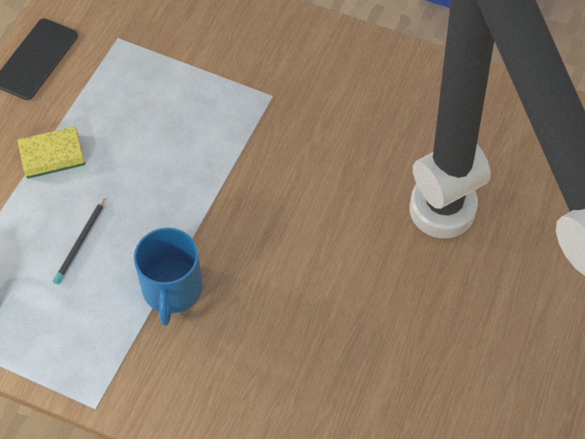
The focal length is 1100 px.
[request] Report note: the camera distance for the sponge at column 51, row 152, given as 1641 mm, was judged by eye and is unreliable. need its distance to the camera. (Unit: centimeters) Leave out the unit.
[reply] 161.6
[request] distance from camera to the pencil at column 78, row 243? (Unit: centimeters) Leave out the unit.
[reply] 156
